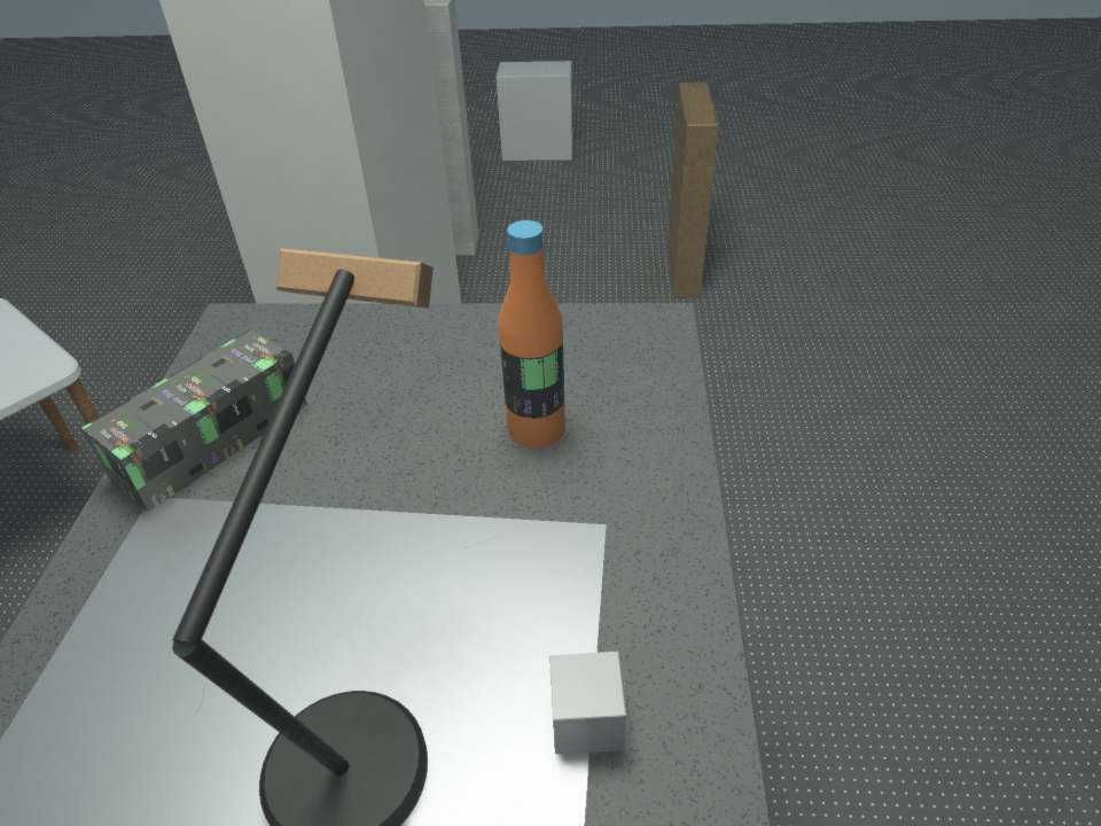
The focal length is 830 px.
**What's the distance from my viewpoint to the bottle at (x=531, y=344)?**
roughly 75.6 centimeters

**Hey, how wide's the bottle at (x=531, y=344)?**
roughly 5.8 centimeters

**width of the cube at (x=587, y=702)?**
roughly 4.9 centimeters

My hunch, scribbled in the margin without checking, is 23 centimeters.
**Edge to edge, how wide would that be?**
roughly 4.9 centimeters

